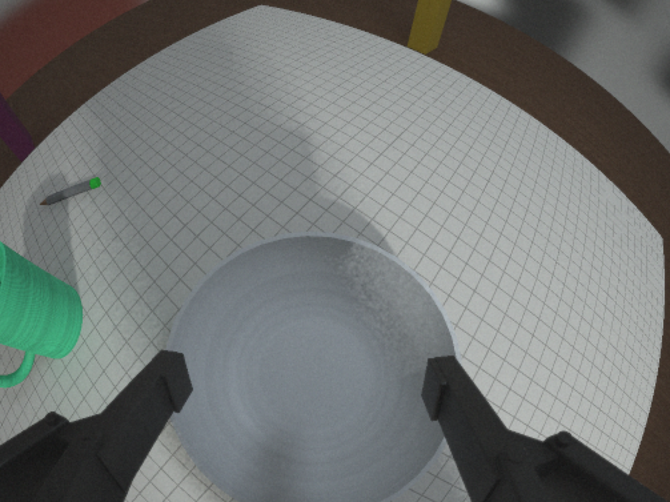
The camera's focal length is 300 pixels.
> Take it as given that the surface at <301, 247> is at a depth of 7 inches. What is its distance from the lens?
It's 7 inches, as stated.
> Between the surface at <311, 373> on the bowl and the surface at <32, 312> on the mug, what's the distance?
7.8 inches
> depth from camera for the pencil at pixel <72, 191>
That's 8.6 inches.
